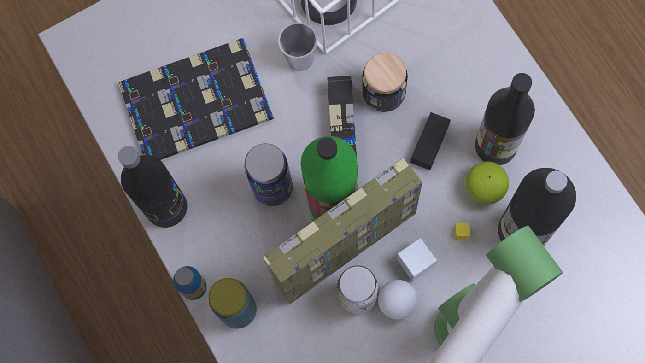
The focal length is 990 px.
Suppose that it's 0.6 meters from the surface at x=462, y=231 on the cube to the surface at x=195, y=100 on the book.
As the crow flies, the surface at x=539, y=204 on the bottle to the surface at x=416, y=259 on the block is 0.3 meters.
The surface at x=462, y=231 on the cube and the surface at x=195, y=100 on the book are 0.6 meters apart.
